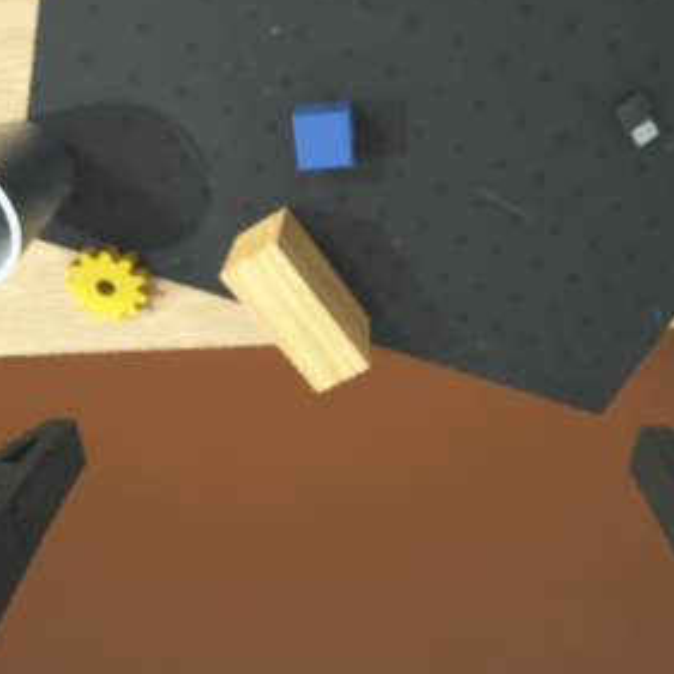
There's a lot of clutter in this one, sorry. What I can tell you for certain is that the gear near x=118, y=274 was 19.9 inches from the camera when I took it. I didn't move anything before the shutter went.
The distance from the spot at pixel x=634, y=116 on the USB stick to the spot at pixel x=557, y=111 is 2.3 inches.
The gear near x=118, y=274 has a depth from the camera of 19.9 inches.
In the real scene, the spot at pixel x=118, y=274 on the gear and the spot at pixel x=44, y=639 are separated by 102.4 inches, point to point.
